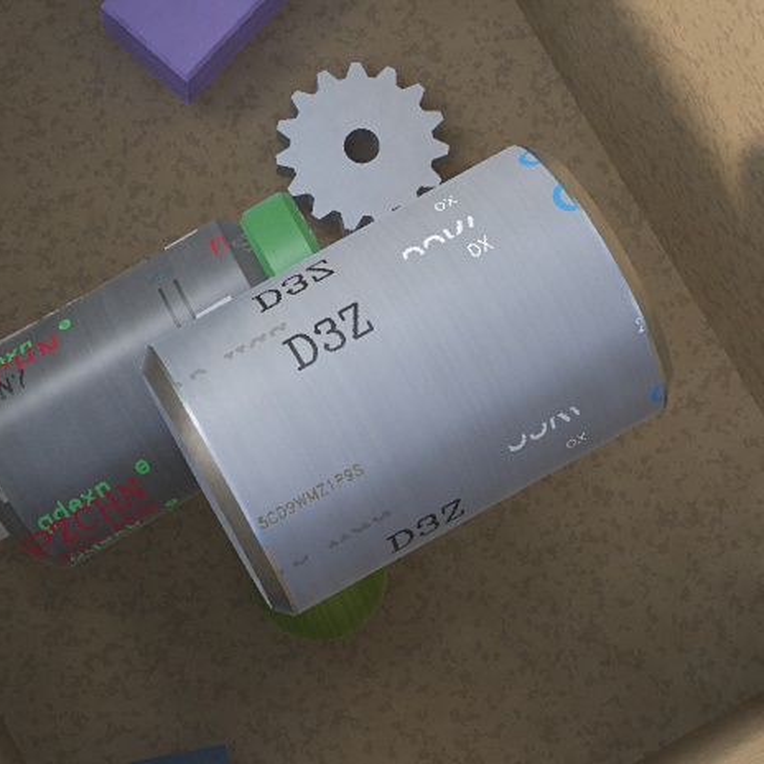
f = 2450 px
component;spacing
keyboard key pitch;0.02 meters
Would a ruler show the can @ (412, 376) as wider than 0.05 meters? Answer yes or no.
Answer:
yes
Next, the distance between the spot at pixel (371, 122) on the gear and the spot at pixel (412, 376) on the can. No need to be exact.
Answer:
Around 0.2 meters, point to point.
